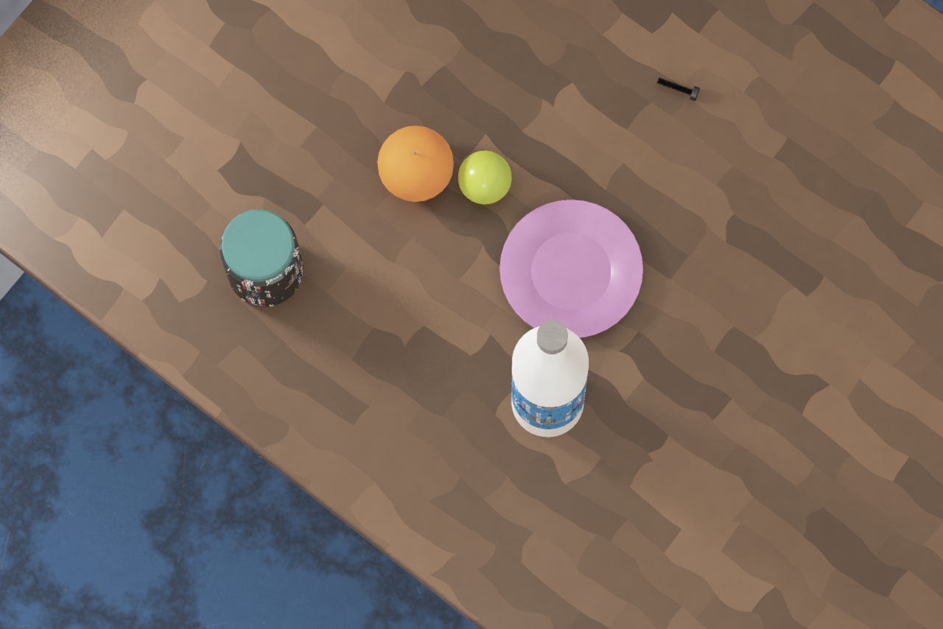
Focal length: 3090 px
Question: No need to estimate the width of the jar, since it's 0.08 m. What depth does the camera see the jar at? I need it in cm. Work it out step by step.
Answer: True size = 8.0 cm (given)
Endpoints: (225, 270), (297, 246)
Size in pixels = √((297 - 225)² + (270 - 246)²) = 76 px
Distance from the camera = focal length · true size / size in pixels = 3090 · 8.0 / 76 = 325.3 cm
